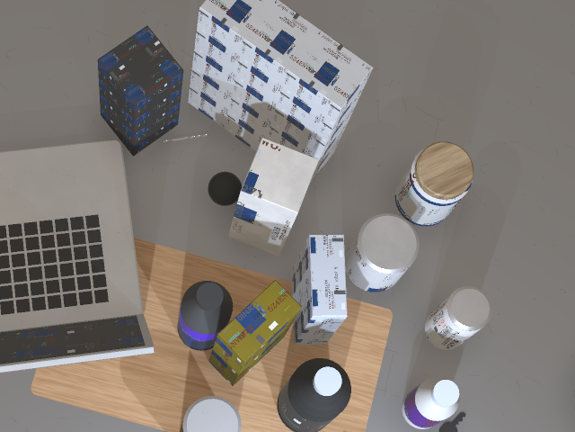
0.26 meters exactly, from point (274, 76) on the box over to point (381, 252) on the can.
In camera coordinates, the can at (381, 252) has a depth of 1.64 meters.
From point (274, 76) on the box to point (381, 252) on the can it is 0.26 meters.
